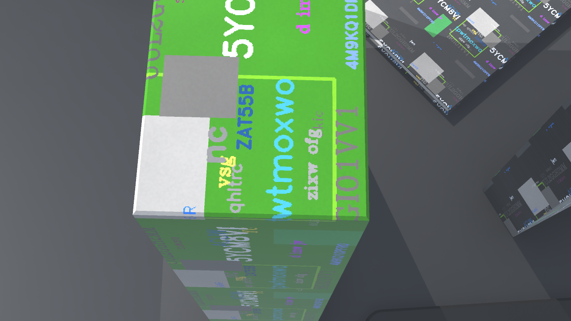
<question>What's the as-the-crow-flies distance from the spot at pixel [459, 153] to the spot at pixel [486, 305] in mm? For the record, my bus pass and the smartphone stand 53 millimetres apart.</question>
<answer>105 millimeters</answer>
